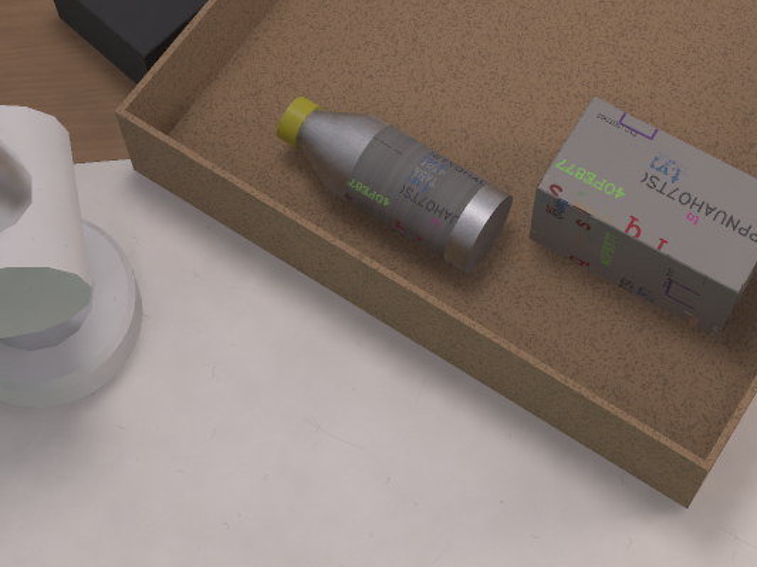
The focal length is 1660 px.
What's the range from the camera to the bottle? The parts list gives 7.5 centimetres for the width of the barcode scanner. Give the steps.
Physical span ~ 5.2 cm
Edges: (368, 213), (412, 138)
Span in pixels = sqrt((412 - 368)**2 + (213 - 138)**2) = 87 px
Distance = focal length * physical span / span in pixels = 1660 * 5.2 / 87 = 99.2 cm
